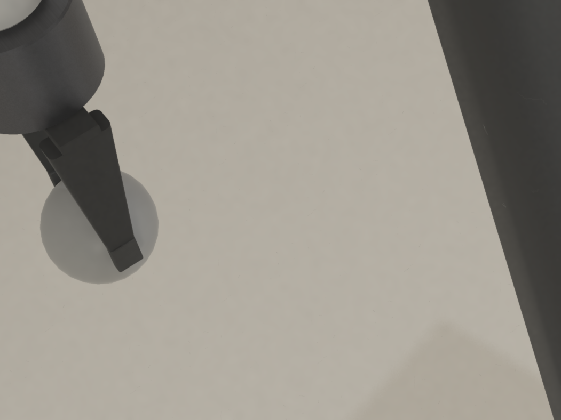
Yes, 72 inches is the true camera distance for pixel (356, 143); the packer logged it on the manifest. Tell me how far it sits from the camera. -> 72 inches
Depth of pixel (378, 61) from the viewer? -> Approximately 75 inches
